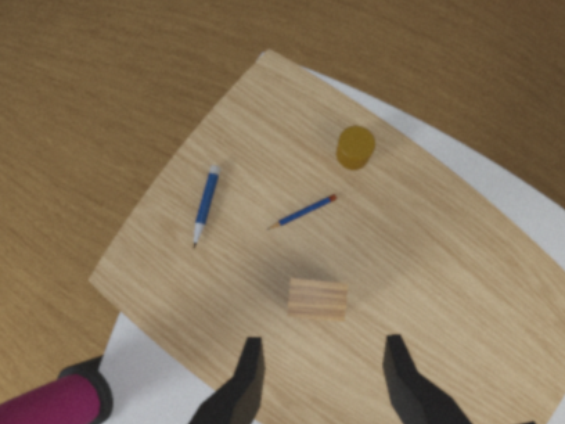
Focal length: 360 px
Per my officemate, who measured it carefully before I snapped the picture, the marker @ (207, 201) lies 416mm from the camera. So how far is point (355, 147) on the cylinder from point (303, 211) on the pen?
about 94mm
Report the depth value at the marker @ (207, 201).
416mm
